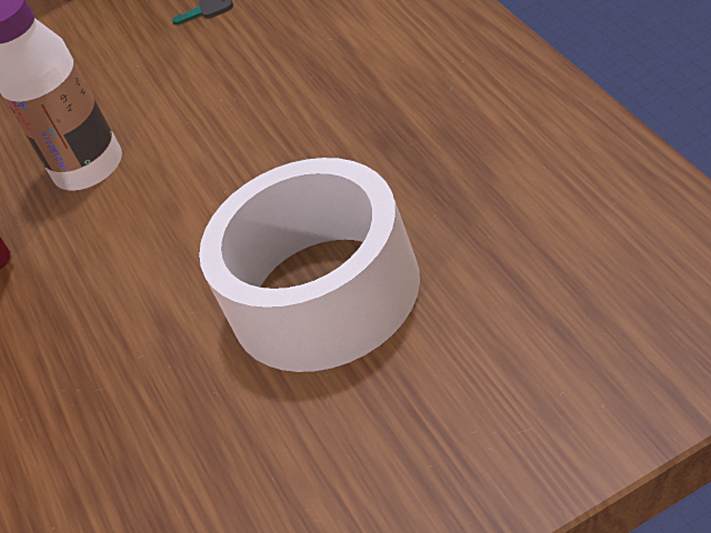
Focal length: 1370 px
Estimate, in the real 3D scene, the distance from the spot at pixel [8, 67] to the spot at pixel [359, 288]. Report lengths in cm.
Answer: It comes to 25.3 cm.
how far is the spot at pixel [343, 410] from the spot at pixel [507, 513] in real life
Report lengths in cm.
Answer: Straight line: 10 cm.
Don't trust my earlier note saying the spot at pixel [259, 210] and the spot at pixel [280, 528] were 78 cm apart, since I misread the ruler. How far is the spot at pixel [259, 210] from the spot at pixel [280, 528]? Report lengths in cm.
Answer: That's roughly 16.9 cm.
